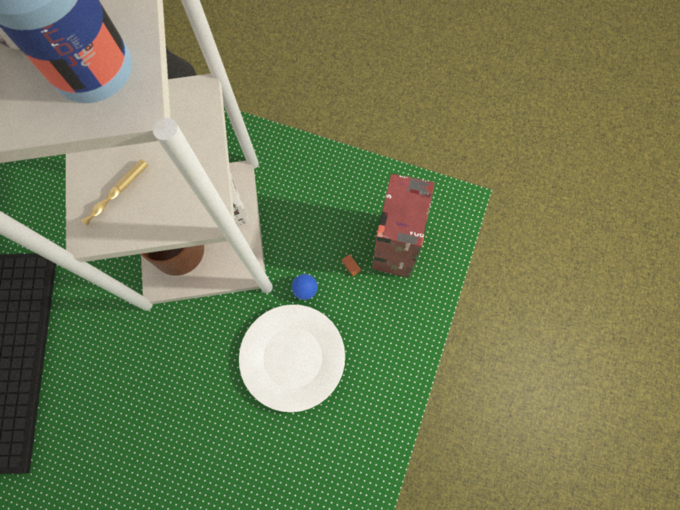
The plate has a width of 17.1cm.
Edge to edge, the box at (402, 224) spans 6.5cm.
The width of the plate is 17.1cm.
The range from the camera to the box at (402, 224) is 80.1cm.
